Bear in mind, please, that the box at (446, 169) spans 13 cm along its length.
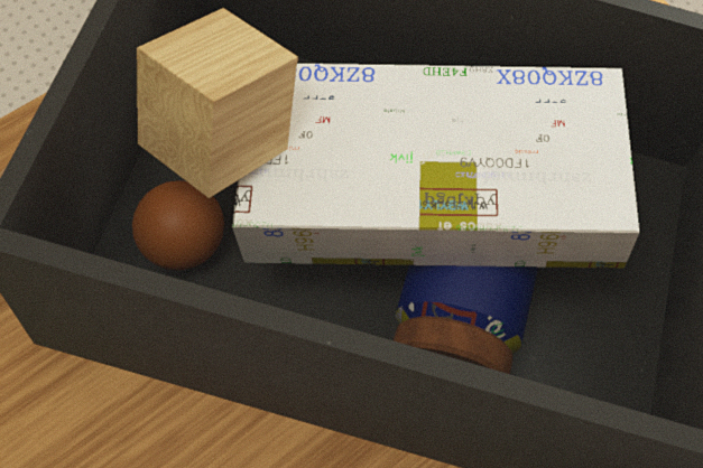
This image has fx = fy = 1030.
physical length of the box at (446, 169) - 13 cm
